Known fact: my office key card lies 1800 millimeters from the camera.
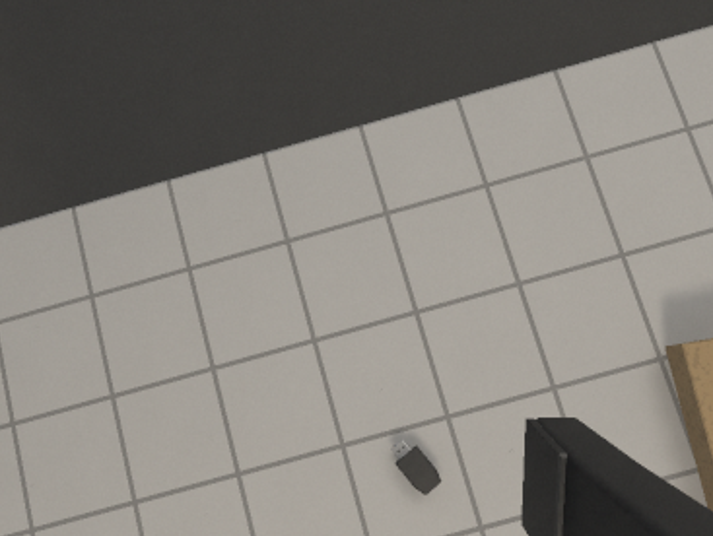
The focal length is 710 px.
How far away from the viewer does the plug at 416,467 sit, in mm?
~368 mm.
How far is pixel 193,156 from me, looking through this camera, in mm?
~1056 mm.
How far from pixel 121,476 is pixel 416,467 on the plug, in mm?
~157 mm.
